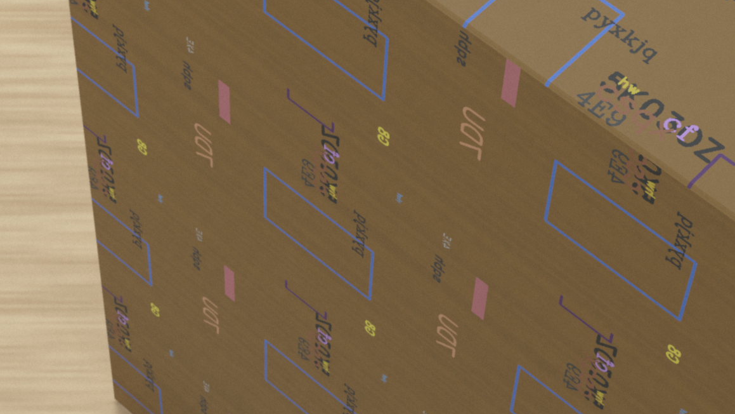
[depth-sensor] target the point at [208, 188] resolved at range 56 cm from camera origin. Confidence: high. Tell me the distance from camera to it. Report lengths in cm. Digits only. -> 56
